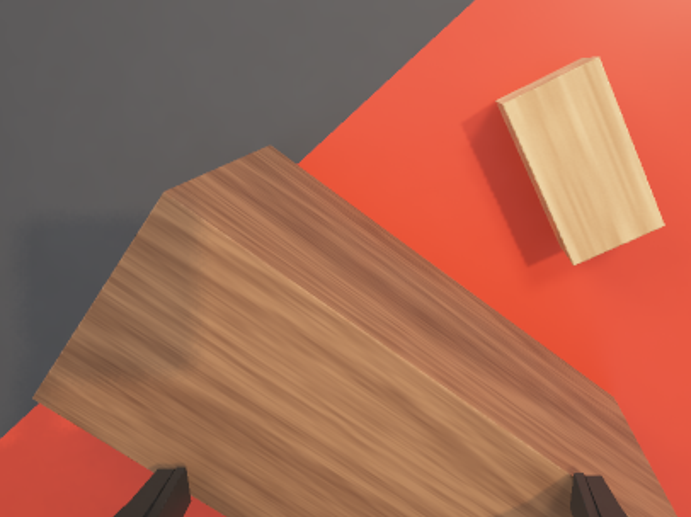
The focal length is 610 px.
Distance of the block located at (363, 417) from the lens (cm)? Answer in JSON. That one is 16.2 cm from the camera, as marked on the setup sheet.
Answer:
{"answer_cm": 16.2}
